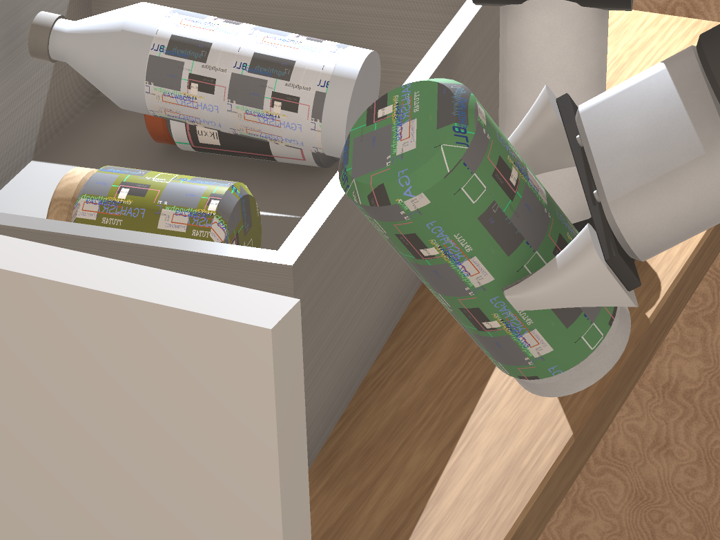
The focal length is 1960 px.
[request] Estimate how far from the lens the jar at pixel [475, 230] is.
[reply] It's 76.2 cm away.
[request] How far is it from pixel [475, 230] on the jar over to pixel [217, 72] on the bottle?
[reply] Close to 42.8 cm.
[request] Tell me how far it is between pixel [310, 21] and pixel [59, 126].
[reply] roughly 18.3 cm
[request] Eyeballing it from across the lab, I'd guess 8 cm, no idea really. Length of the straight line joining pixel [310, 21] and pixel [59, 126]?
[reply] 18.3 cm or so.
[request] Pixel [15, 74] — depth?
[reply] It's about 123.7 cm away.
